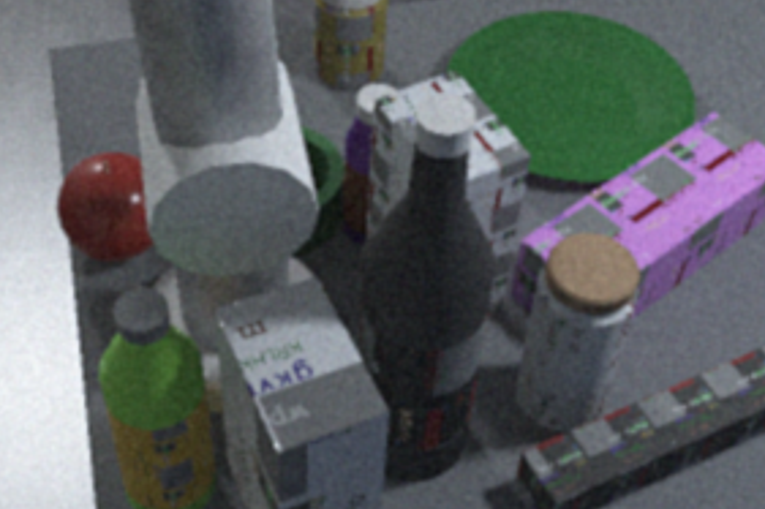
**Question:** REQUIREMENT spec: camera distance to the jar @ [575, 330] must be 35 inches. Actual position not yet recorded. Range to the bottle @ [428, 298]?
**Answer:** roughly 27 inches

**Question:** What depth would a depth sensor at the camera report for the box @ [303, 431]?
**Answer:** roughly 25 inches

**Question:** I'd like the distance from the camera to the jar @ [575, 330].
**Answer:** roughly 30 inches

